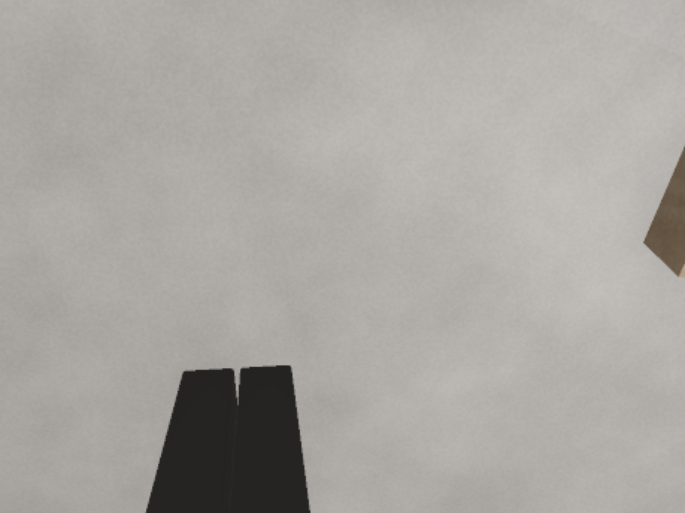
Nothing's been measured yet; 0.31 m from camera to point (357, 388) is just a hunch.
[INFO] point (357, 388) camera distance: 0.201 m
